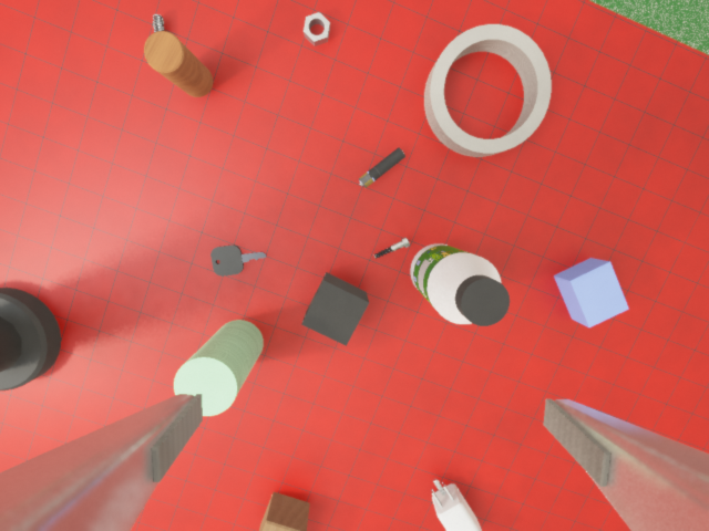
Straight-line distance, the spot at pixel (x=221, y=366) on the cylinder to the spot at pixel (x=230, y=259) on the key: 11 cm.
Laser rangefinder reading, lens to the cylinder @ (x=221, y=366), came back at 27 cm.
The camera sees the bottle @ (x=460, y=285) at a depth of 25 cm.
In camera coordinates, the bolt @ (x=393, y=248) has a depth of 35 cm.
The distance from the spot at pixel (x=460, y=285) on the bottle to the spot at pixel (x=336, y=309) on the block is 11 cm.
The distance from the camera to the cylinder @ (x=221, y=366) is 27 cm.
